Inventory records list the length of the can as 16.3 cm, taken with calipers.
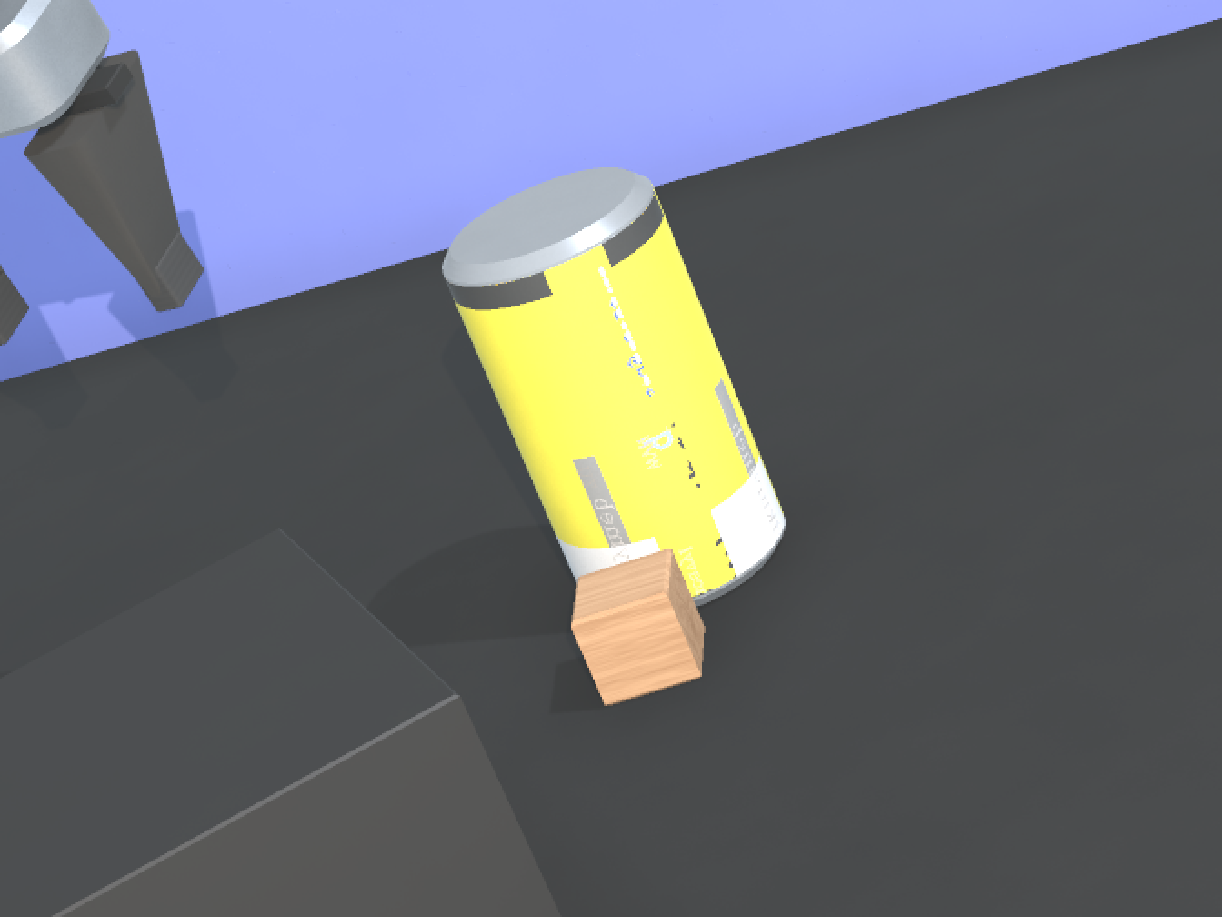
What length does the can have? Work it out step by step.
True size = 16.3 cm, as given
Answer: 16.3 cm
